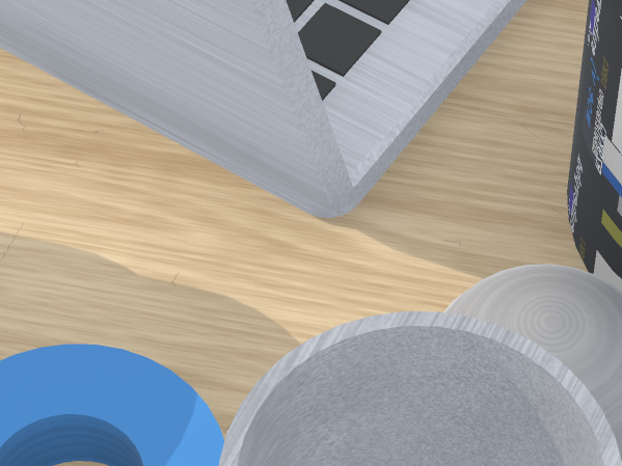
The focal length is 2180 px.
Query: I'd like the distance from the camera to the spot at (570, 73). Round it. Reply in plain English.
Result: The range from the camera to the spot at (570, 73) is 52cm.
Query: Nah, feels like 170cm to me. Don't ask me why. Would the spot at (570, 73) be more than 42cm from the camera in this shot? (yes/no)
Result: yes
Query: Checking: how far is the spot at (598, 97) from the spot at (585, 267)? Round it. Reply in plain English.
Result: The direct distance between the spot at (598, 97) and the spot at (585, 267) works out to 6cm.
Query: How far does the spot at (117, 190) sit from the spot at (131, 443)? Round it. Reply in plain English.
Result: The 3D distance between the spot at (131, 443) and the spot at (117, 190) comes to 8cm.
